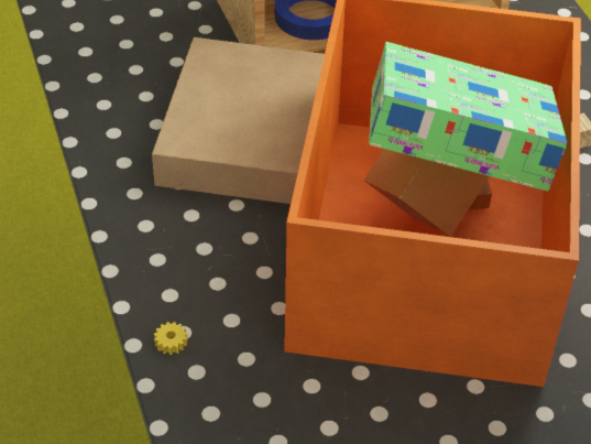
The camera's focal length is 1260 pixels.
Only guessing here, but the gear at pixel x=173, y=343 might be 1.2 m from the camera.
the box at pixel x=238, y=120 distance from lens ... 1.6 m.
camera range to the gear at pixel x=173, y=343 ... 1.4 m.
